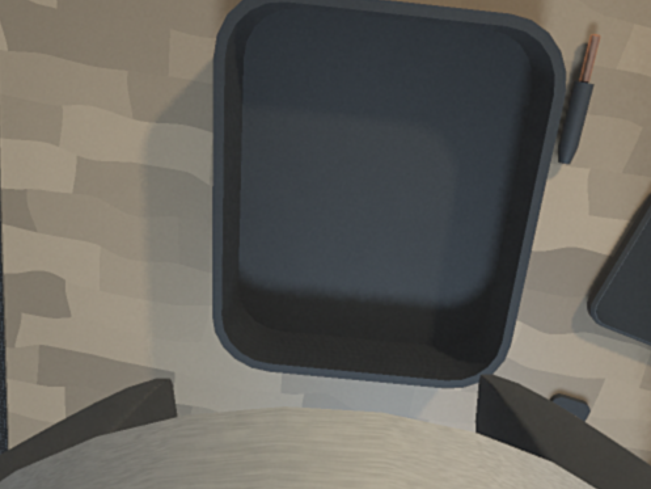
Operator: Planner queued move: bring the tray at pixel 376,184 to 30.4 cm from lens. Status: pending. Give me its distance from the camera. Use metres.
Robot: 0.241 m
